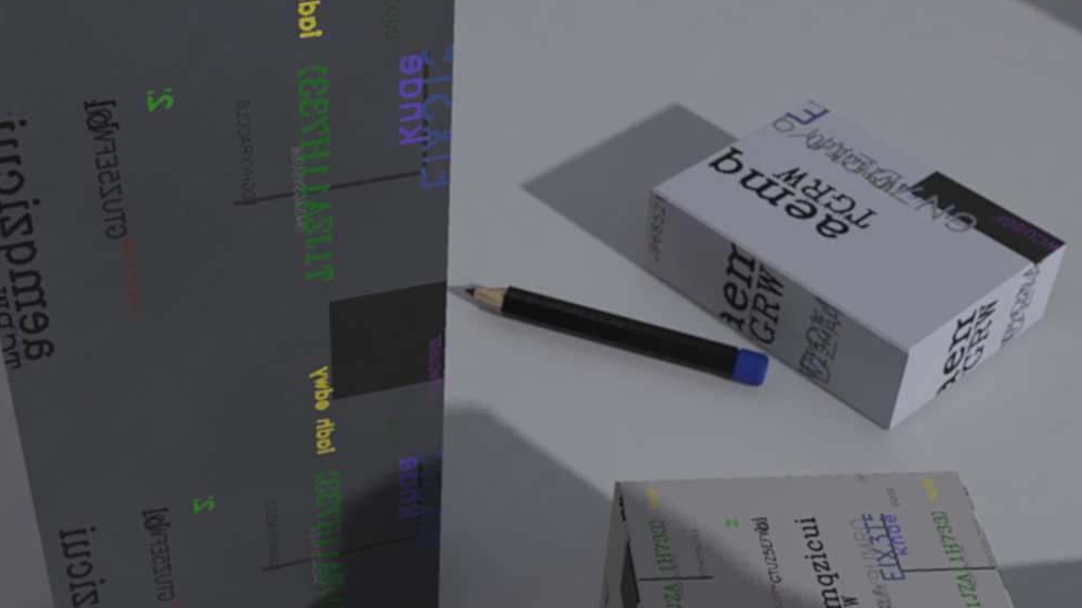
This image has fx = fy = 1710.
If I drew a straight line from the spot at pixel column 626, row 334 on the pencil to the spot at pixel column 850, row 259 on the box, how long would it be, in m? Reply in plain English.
0.06 meters
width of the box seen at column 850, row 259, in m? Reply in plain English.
That'd be about 0.09 meters.
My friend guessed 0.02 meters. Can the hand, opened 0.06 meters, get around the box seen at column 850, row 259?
No.
